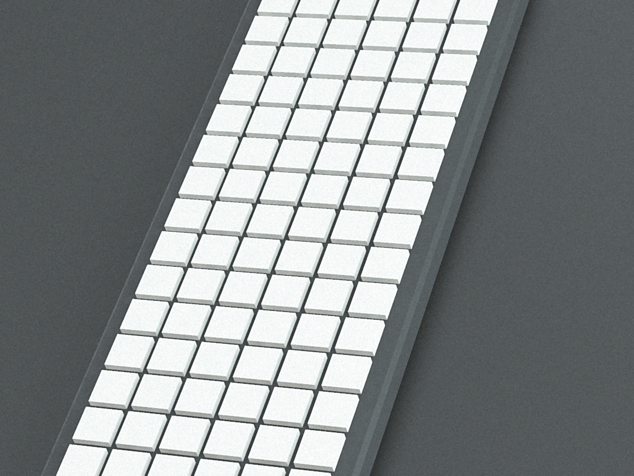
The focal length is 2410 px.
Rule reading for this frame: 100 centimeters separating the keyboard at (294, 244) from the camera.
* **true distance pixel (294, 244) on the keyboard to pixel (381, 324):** 6.2 centimeters.
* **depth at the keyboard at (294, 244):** 100 centimeters.
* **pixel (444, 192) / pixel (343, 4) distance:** 13.1 centimeters.
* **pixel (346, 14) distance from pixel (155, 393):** 22 centimeters.
